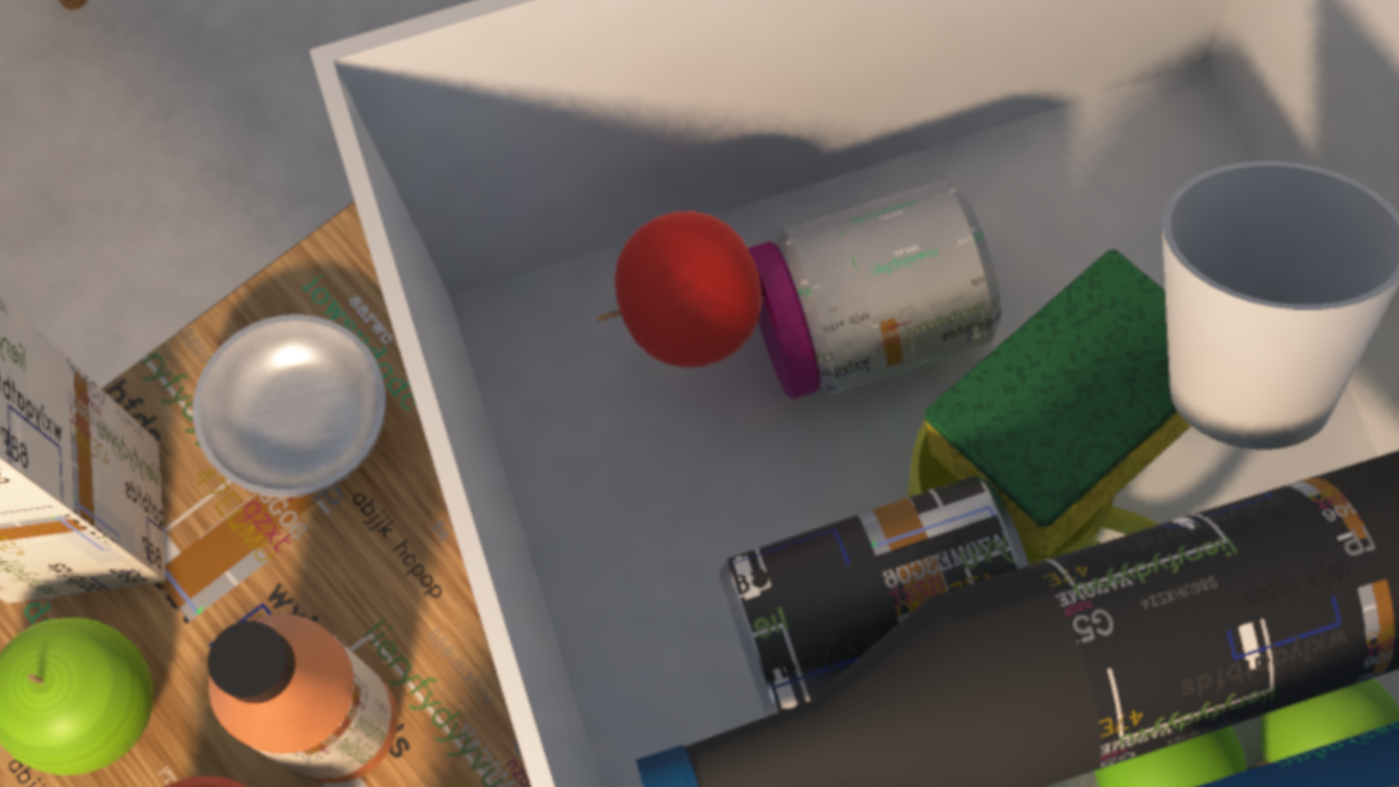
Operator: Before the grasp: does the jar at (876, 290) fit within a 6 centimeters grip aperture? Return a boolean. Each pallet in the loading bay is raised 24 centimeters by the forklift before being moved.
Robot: False.
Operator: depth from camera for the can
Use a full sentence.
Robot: Measured from the camera, the can is 70 centimeters away.
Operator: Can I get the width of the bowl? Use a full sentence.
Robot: Edge to edge, the bowl spans 9 centimeters.
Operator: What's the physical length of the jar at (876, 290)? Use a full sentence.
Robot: The span of the jar at (876, 290) along its longest direction is 10 centimeters.
